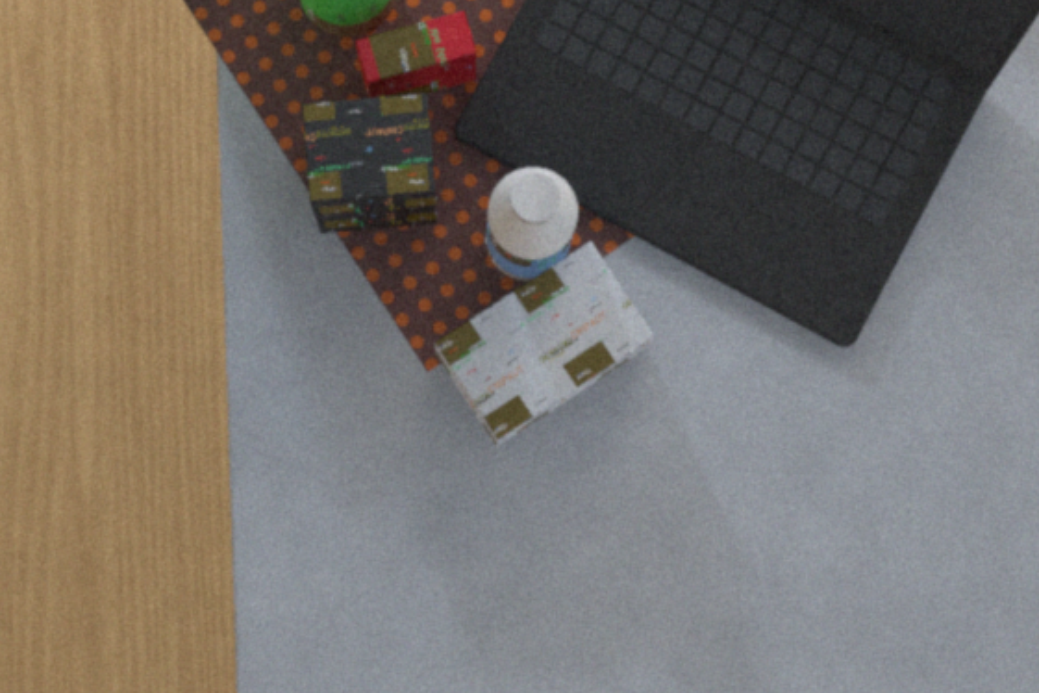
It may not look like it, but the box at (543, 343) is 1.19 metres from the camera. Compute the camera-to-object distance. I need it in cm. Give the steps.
Distance from the camera = 119.0 cm (your figure)
No estimate is needed, so the answer is 119.0 cm.
